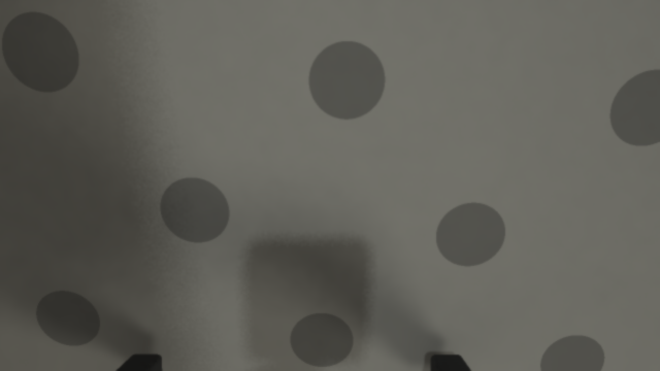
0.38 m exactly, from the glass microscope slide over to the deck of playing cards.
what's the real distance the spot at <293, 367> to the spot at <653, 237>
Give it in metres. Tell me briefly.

Close to 0.118 m.

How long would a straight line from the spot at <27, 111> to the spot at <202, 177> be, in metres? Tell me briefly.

Roughly 0.051 m in a straight line.

